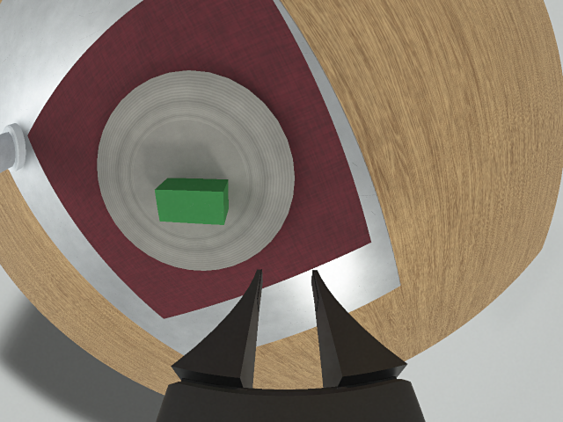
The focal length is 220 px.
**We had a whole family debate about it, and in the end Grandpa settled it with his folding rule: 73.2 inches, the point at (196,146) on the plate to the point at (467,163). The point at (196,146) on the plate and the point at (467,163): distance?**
73.2 inches

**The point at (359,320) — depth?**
roughly 76 inches

